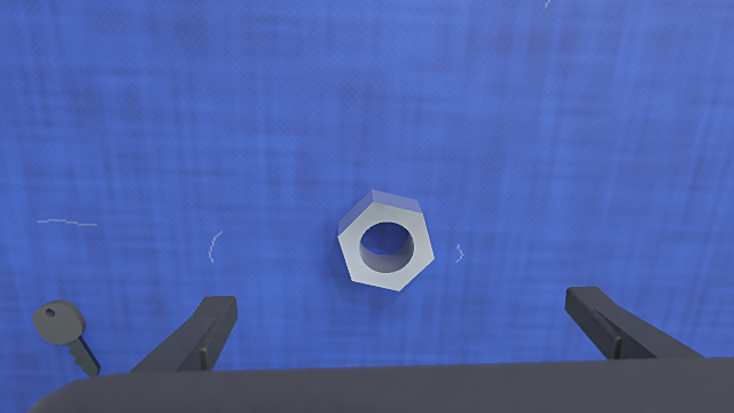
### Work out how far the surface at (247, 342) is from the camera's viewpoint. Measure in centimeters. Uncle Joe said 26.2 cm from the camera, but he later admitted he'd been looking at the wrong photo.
20.6 cm

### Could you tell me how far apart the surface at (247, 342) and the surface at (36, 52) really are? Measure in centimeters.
13.6 cm

